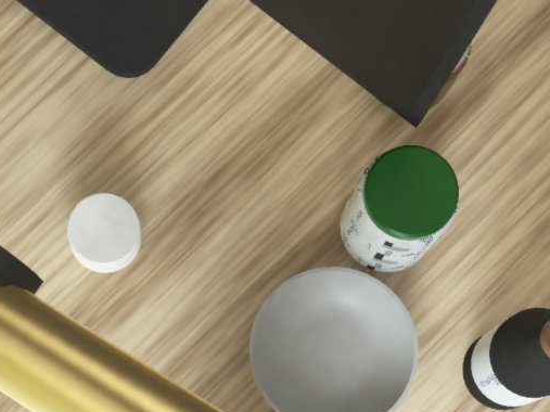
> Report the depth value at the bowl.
1.39 m
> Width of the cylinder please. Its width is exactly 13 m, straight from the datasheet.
Roughly 0.05 m. The 13 m figure must have the wrong number or unit.
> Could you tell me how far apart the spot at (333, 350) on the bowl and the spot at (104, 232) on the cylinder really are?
0.19 m
